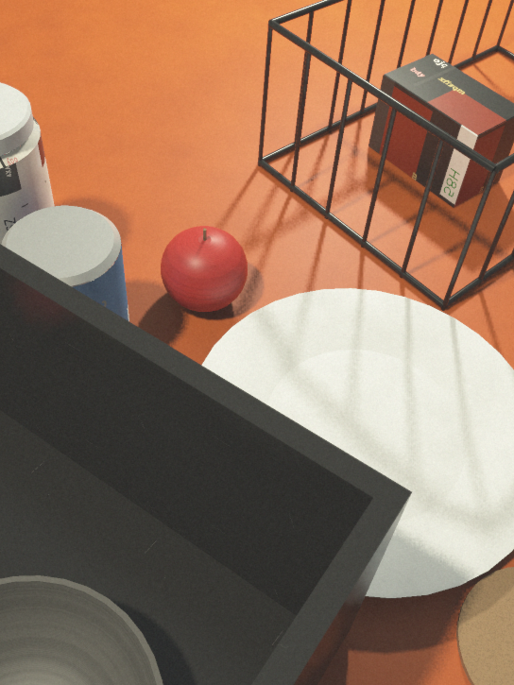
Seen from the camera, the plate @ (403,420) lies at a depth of 537mm.
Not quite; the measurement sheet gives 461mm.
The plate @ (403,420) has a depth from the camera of 461mm.
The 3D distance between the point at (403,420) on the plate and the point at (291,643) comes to 244mm.
